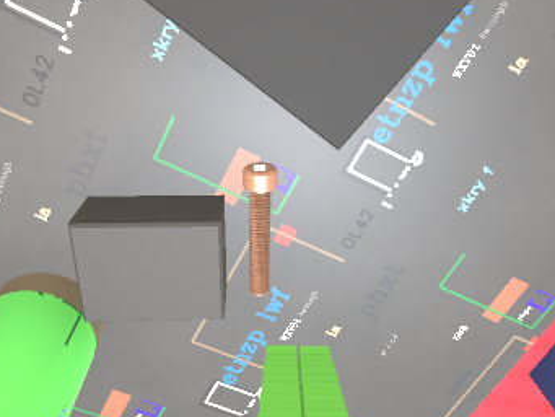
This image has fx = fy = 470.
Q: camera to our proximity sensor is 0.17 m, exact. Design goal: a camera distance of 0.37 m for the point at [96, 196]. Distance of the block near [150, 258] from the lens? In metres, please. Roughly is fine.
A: 0.2 m
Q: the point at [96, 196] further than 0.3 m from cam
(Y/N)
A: N
